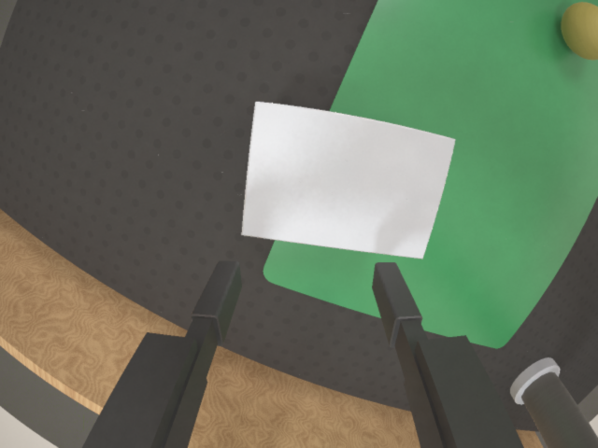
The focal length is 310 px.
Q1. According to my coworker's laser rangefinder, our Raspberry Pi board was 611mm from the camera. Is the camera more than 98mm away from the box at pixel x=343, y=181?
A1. Yes

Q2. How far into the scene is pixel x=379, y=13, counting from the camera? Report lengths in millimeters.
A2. Approx. 194mm

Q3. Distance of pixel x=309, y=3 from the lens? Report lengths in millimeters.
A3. Approx. 194mm

